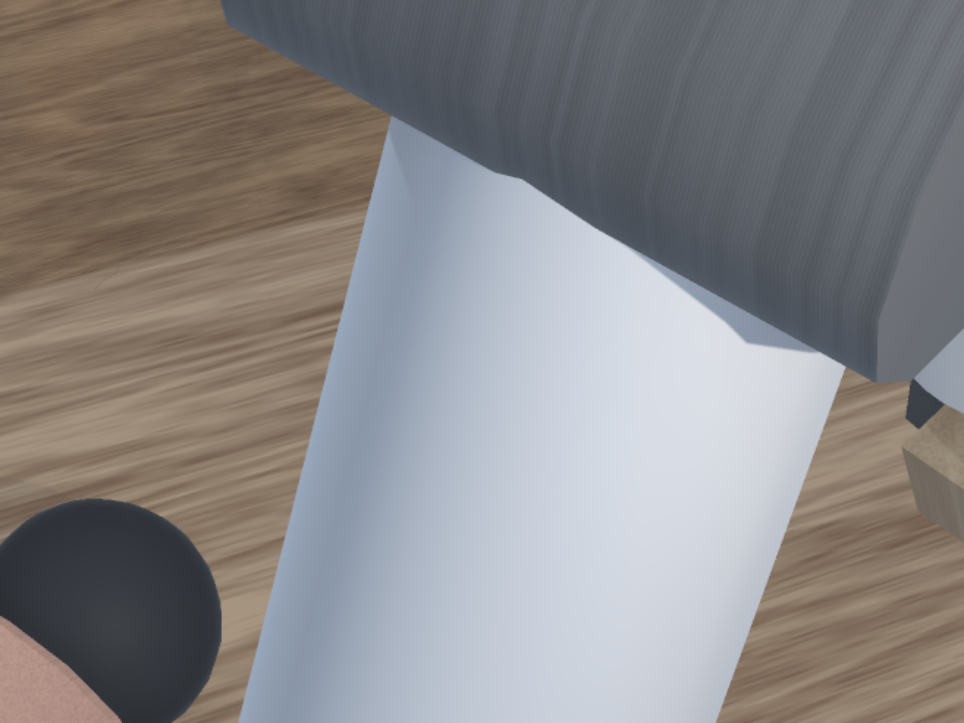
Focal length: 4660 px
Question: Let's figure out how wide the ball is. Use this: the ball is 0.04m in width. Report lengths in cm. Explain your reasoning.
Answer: Real size ≈ 4.0 cm, as given
Answer: 4.0 cm
